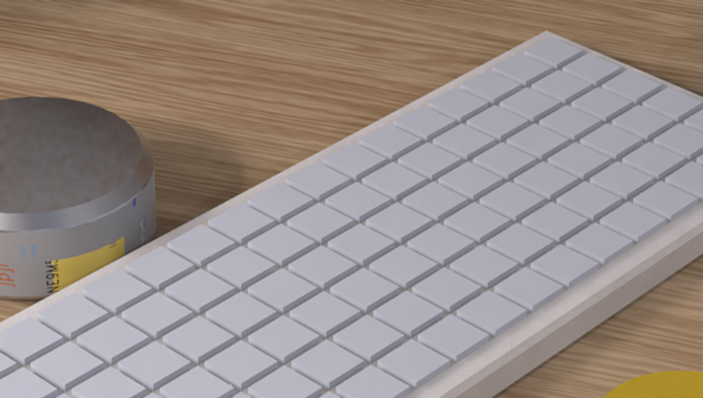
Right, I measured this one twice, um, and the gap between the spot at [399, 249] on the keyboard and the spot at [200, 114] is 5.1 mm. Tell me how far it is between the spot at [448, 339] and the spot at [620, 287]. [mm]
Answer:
71 mm
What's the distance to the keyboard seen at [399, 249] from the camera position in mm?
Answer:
756 mm
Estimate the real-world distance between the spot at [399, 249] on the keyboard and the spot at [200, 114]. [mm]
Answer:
It looks closer to 139 mm, so I'd double-check that 5.1 mm.
